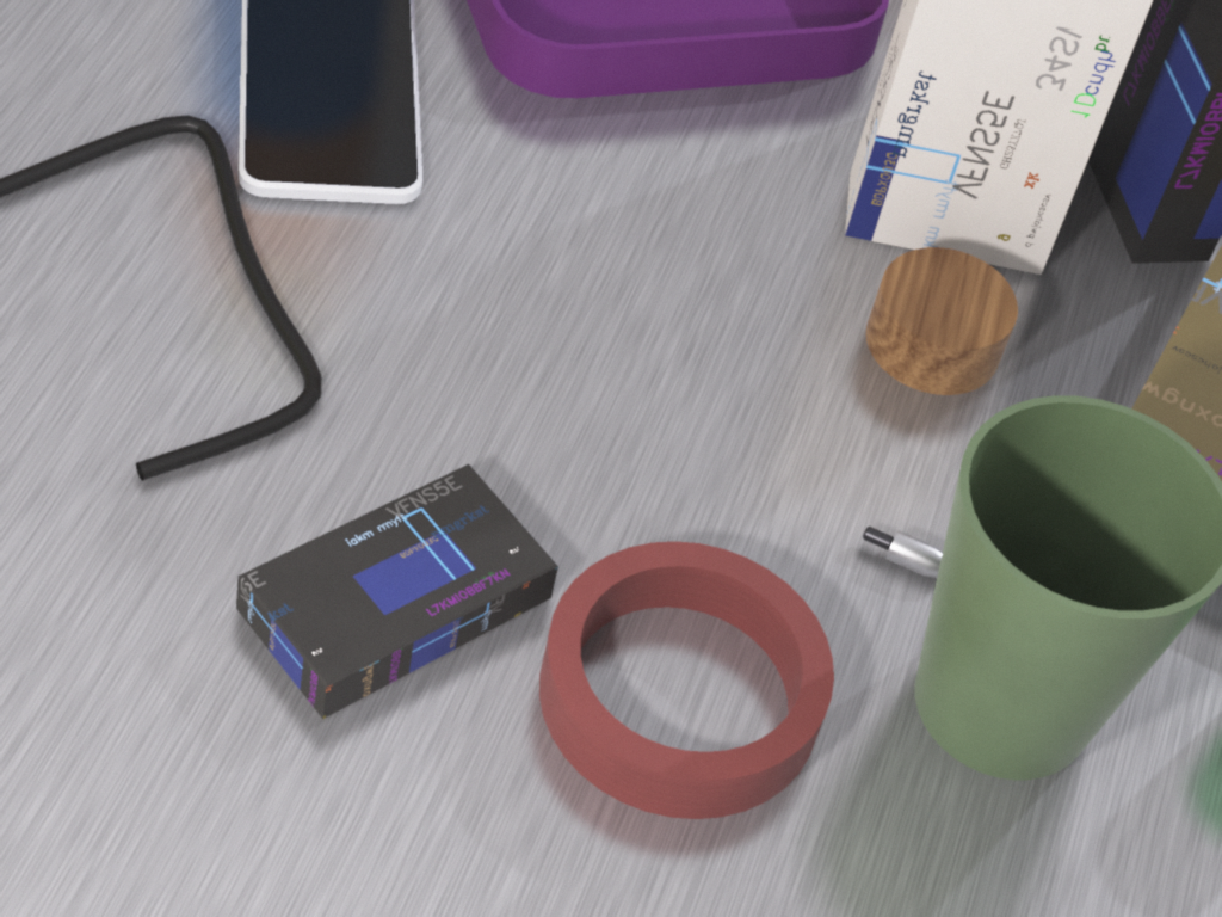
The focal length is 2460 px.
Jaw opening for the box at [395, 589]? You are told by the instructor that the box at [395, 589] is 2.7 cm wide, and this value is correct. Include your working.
True size = 2.7 cm (your figure)
So the width is 2.7 cm.
